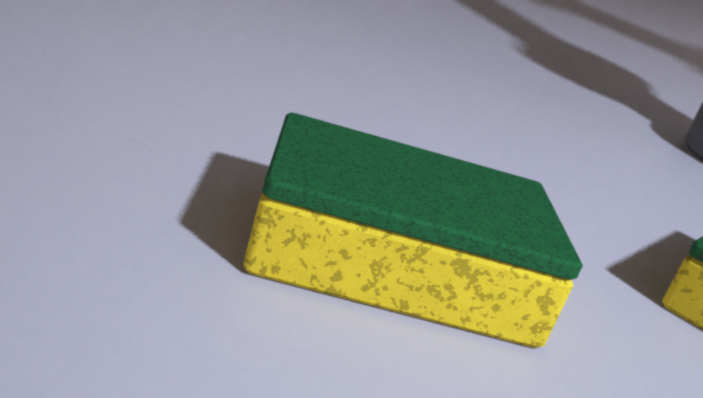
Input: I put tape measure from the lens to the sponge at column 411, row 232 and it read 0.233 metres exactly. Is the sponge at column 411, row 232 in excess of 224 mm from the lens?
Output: yes
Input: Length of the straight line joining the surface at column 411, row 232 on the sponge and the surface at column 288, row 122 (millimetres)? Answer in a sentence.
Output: The straight-line distance between the surface at column 411, row 232 on the sponge and the surface at column 288, row 122 is 70 mm.
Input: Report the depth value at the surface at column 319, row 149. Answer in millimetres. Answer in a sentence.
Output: In camera coordinates, the surface at column 319, row 149 has a depth of 260 mm.
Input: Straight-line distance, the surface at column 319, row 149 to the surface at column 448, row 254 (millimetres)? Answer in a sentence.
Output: A string stretched from the surface at column 319, row 149 to the surface at column 448, row 254 would measure 59 mm.
